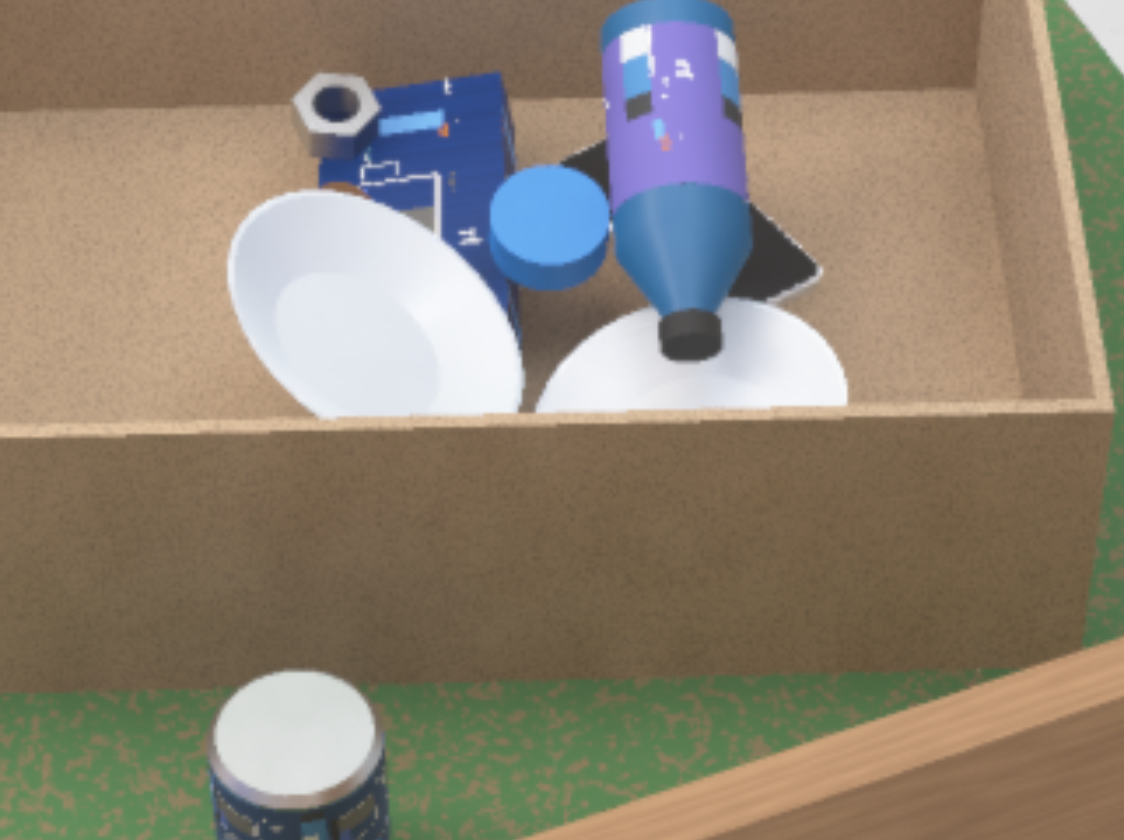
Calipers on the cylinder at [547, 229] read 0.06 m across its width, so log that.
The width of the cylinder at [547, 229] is 0.06 m.
